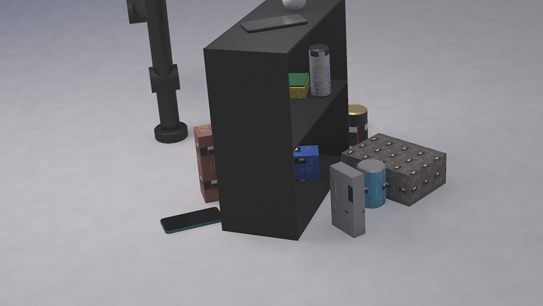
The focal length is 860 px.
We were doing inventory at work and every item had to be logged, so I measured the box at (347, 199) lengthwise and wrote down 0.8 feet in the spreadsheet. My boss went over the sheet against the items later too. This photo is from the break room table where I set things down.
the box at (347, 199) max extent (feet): 0.8
